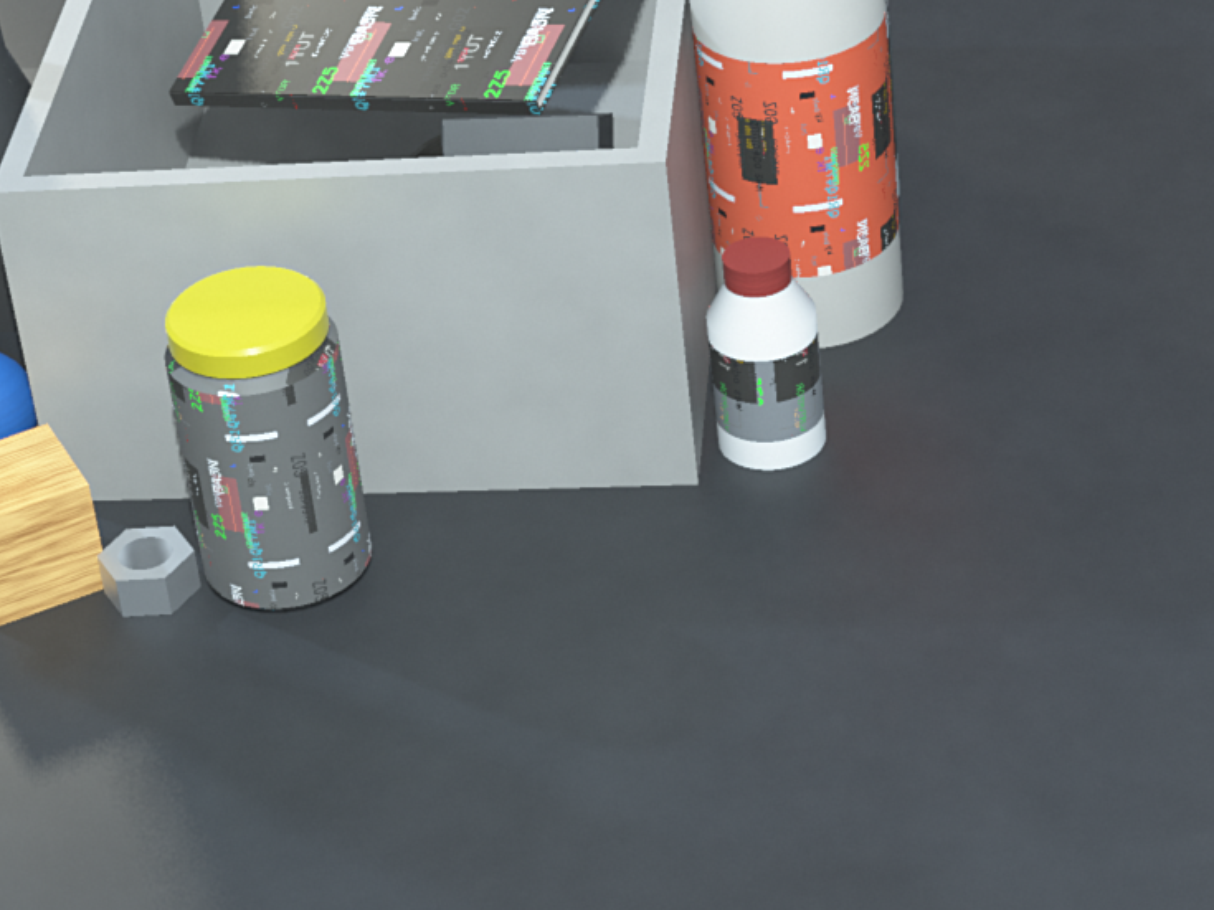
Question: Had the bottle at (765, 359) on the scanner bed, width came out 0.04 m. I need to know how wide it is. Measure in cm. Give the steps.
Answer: True size = 4.0 cm, as given
No estimate is needed, so the answer is 4.0 cm.
